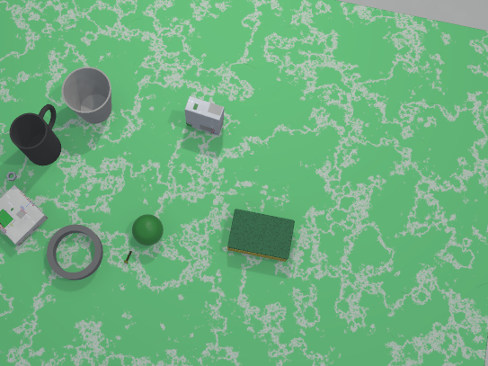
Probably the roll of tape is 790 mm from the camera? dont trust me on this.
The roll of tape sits 1181 mm from the camera.
